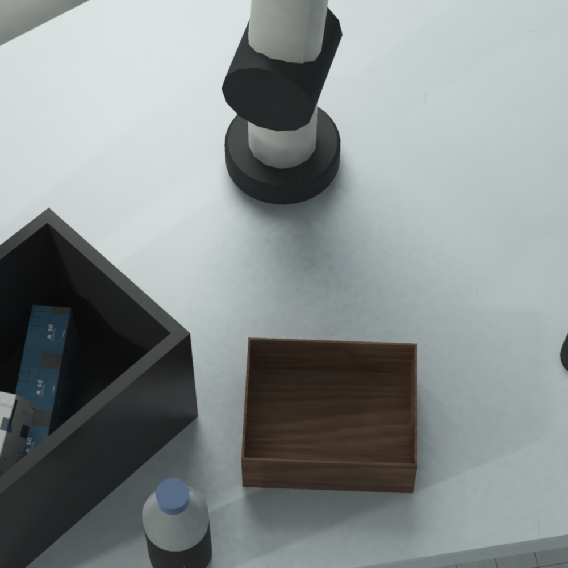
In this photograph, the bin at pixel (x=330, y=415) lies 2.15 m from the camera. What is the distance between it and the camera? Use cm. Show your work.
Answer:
Depth = 215.0 cm, as given
So the depth is 215.0 cm.
